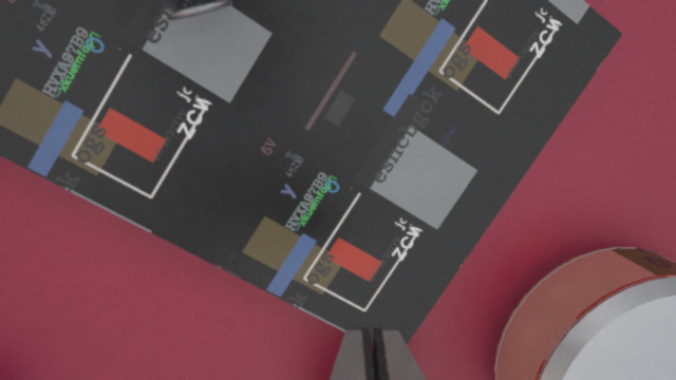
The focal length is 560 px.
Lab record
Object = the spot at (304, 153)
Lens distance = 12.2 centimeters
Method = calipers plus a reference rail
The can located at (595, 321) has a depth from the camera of 12.8 centimeters.
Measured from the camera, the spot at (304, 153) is 12.2 centimeters away.
